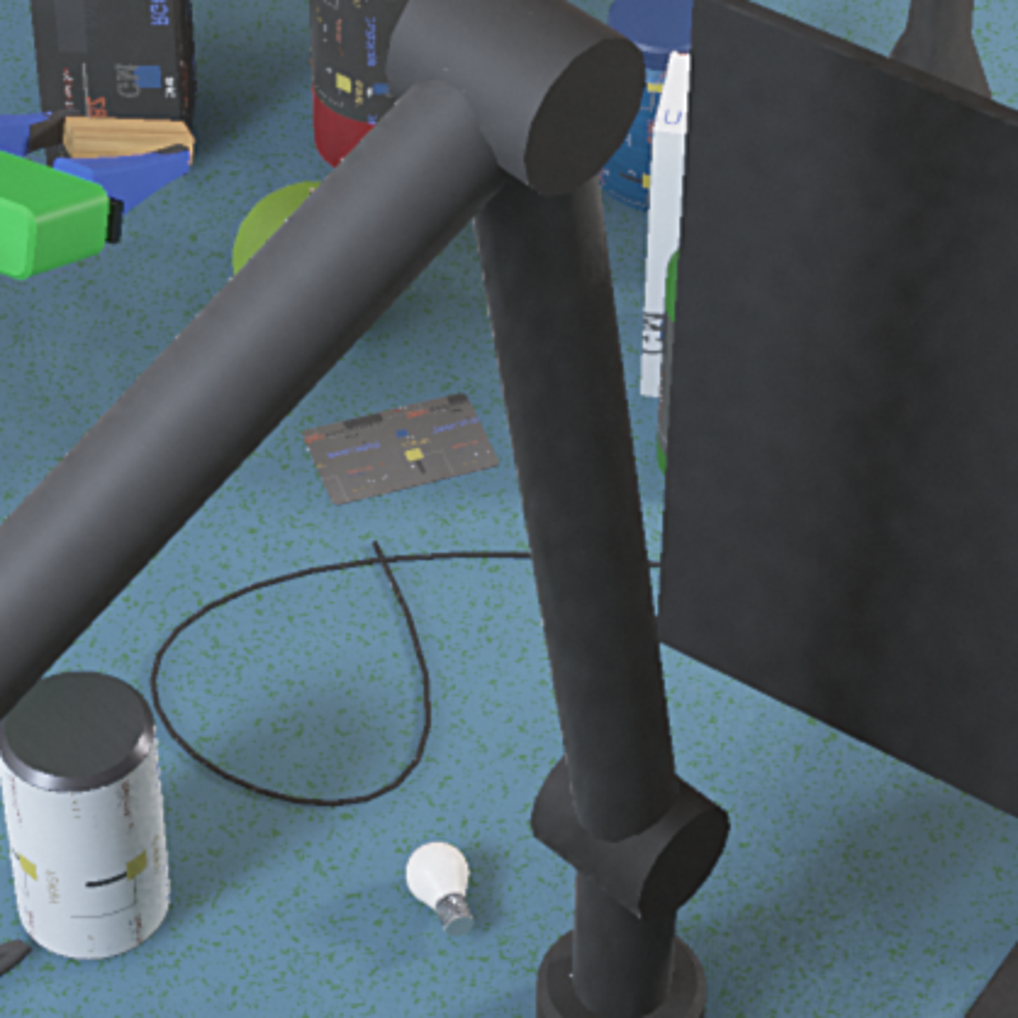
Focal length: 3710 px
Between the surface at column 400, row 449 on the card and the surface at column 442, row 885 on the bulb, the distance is 0.29 m.
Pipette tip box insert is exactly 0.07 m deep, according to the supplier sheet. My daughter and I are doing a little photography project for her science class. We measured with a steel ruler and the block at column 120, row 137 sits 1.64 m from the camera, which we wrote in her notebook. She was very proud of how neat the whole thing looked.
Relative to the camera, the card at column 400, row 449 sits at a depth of 1.83 m.
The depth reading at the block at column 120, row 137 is 1.64 m.
